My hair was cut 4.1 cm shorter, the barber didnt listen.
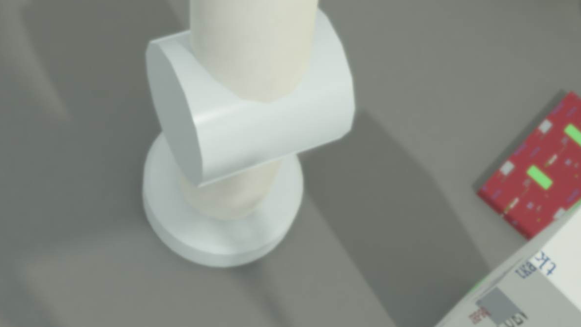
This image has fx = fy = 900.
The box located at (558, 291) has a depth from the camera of 45 cm.
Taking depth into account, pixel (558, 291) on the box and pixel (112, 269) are 30.6 cm apart.
